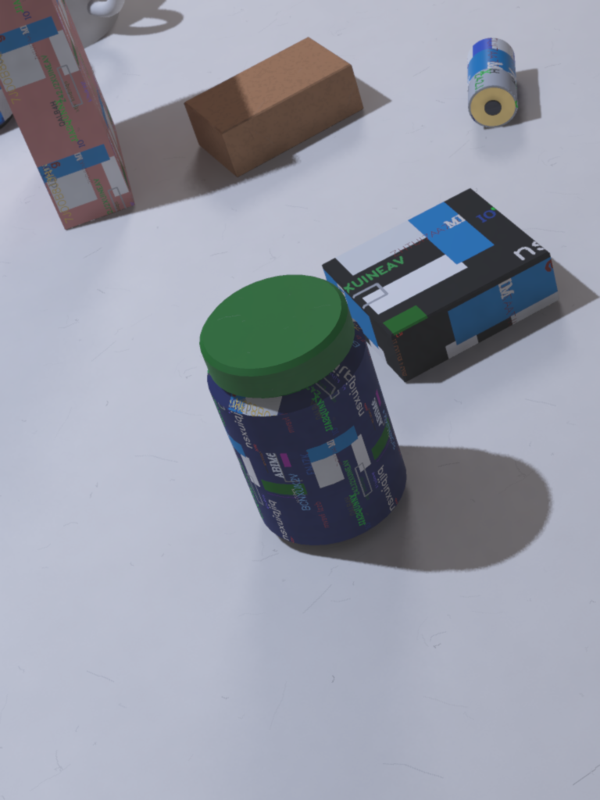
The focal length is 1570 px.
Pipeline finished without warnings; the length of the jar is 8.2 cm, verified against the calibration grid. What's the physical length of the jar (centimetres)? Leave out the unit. 8.2
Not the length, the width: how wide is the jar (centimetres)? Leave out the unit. 4.7
